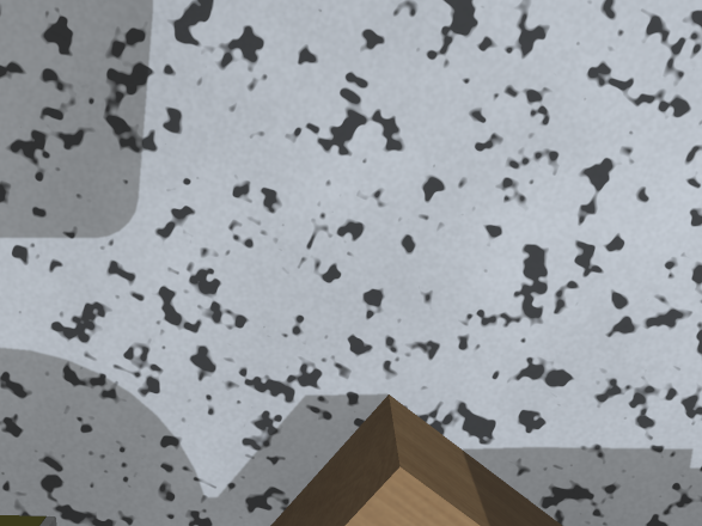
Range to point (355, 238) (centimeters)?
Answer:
Roughly 8.1 centimeters.
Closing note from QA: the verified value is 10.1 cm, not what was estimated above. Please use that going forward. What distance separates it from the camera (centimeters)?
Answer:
The depth is 10.1 centimeters.
